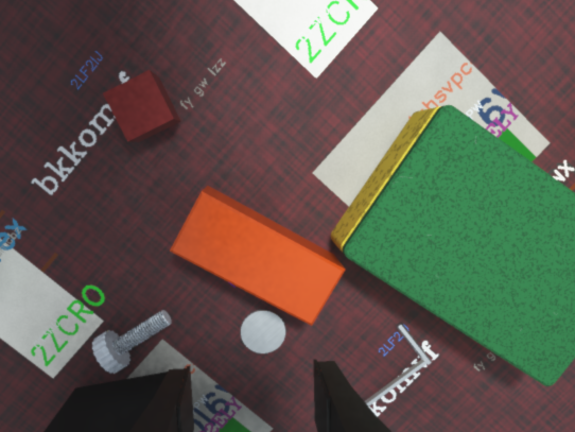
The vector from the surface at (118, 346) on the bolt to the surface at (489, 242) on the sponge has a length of 0.169 metres.
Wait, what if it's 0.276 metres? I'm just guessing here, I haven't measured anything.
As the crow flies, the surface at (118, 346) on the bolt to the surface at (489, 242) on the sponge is 0.169 metres.
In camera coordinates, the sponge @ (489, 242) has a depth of 0.202 metres.
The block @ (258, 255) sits 0.201 metres from the camera.
